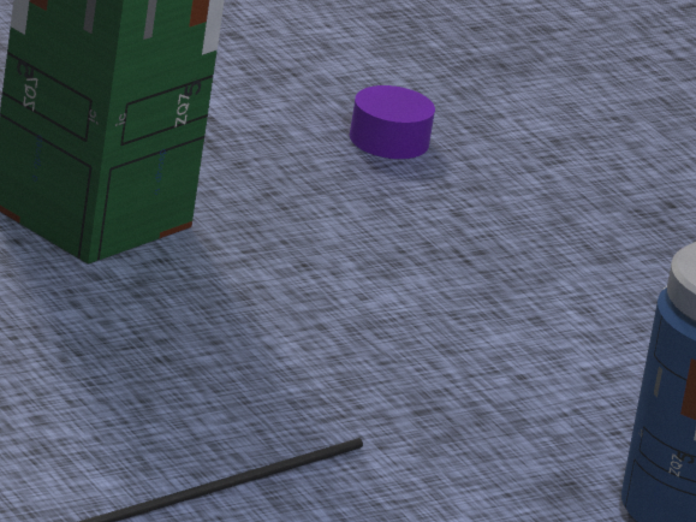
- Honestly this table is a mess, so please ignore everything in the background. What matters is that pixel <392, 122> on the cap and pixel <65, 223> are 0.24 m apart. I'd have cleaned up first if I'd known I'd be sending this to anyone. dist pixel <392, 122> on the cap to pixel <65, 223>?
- 0.24 m
